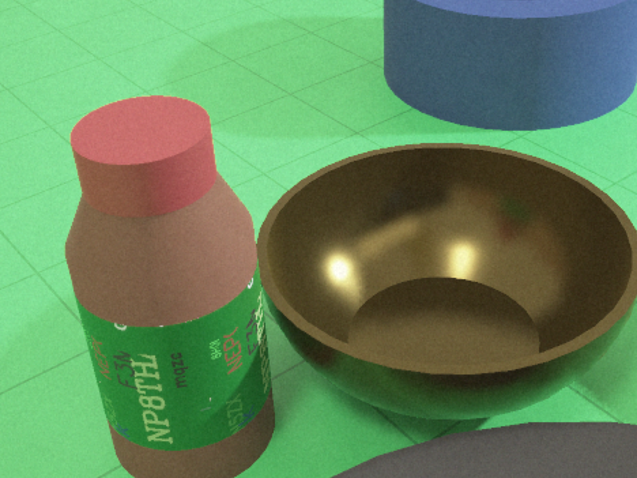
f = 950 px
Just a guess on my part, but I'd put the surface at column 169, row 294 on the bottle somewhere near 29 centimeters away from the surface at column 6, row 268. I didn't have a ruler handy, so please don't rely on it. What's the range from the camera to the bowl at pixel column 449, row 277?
29.7 centimeters

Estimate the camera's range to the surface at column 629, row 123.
37.7 centimeters

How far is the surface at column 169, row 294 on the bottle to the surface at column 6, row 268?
13.7 centimeters

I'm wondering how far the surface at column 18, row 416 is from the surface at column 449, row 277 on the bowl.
13.4 centimeters

